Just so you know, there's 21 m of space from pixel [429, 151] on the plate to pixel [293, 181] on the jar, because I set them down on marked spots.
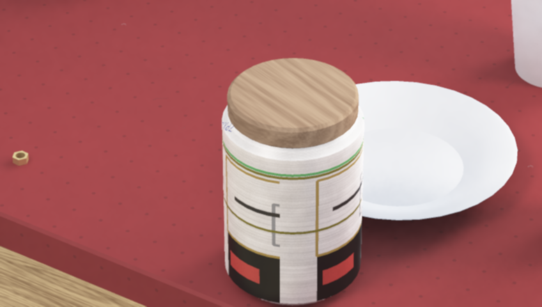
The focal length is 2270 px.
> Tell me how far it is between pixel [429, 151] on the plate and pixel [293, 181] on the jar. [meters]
I think there's been a mix-up: it looks like 0.21 m, not 21 m.
